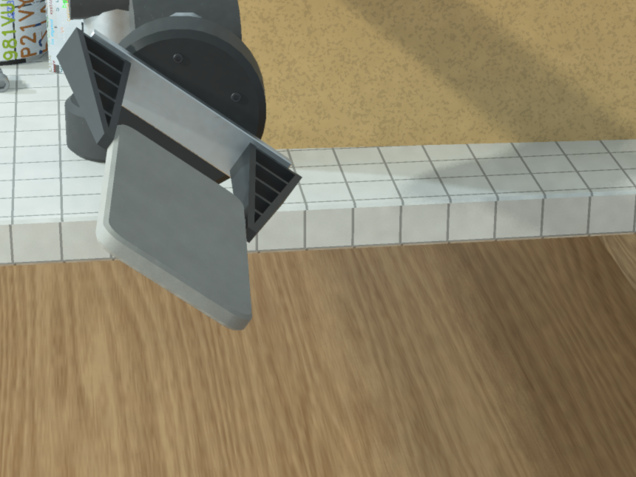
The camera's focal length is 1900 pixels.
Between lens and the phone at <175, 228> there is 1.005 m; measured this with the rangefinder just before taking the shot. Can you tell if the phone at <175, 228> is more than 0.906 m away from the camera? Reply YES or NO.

YES

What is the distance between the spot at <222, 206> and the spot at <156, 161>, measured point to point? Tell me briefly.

0.046 m

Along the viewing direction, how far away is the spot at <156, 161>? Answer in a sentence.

It's 1.085 m away.

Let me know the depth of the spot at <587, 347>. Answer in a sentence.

The depth is 3.185 m.

